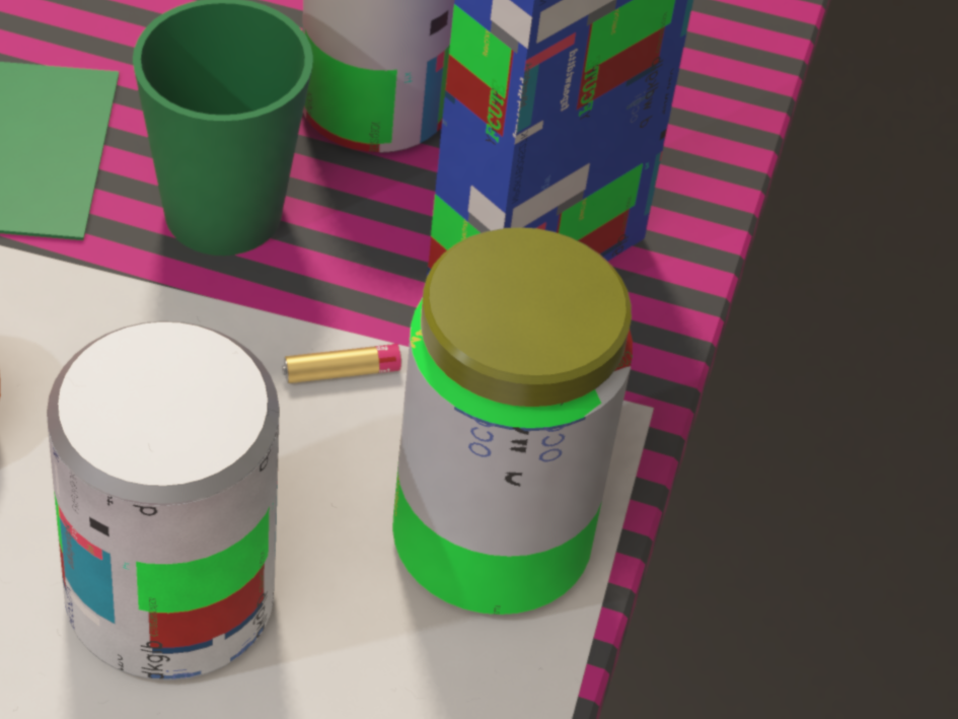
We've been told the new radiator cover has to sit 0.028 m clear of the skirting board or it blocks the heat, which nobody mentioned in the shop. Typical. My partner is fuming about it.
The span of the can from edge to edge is 0.071 m.
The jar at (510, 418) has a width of 0.069 m.
